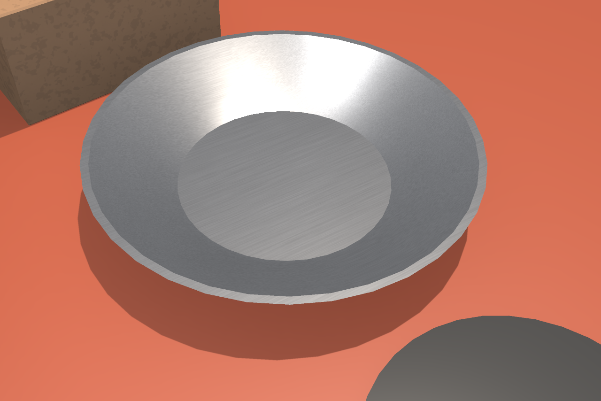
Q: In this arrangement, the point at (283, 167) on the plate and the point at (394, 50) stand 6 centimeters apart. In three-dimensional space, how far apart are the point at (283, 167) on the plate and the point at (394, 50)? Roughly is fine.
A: 6 centimeters
